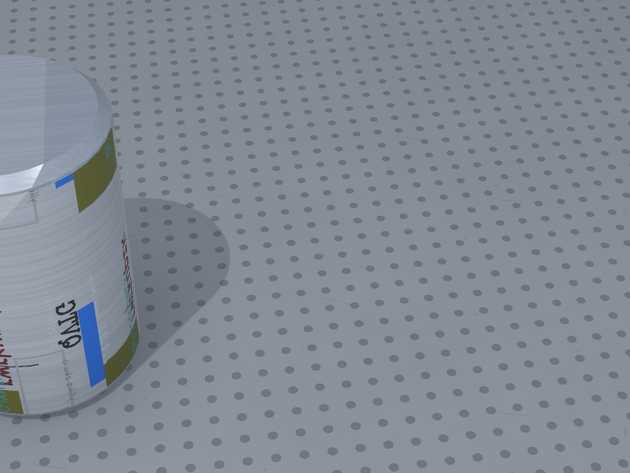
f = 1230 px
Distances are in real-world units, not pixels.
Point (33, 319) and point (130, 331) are 51 mm apart.
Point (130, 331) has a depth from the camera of 451 mm.
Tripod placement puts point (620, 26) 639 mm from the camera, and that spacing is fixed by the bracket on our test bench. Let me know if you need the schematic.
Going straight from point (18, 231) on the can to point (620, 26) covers 376 mm.
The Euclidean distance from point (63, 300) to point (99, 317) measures 21 mm.
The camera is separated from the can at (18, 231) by 382 mm.
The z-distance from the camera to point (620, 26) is 639 mm.
